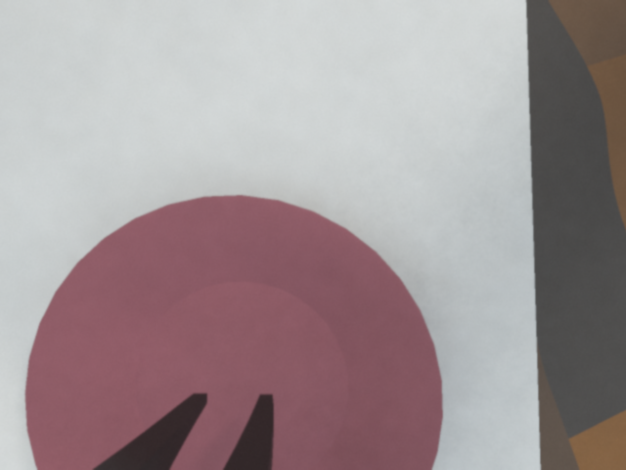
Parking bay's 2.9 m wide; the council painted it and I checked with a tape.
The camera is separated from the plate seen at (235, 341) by 0.16 m.
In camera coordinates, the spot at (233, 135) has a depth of 0.16 m.
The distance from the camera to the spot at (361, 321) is 0.15 m.
